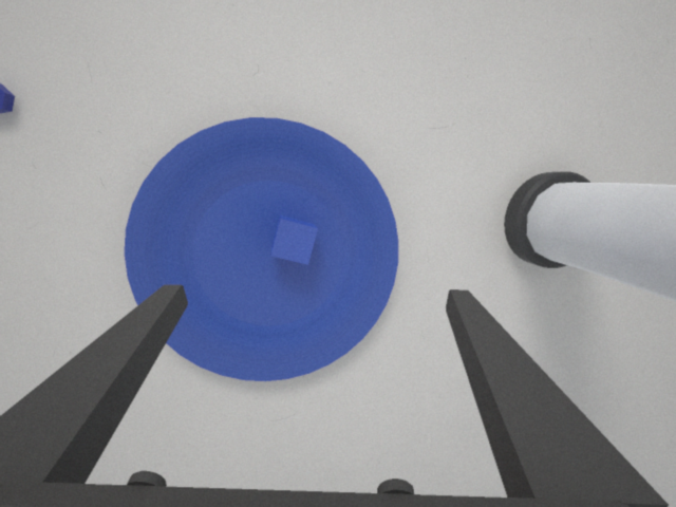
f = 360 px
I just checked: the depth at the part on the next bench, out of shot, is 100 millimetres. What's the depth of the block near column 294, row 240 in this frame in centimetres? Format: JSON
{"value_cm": 27.4}

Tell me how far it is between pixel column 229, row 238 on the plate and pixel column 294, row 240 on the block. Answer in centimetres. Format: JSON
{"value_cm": 6}

